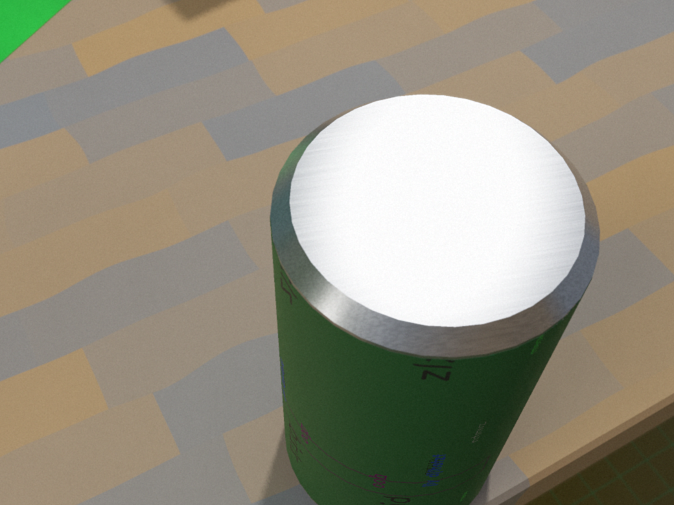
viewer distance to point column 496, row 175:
16.4 centimetres
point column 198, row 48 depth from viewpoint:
36.3 centimetres
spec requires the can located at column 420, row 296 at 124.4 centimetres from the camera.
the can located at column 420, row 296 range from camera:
14.7 centimetres
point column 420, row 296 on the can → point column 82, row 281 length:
17.9 centimetres
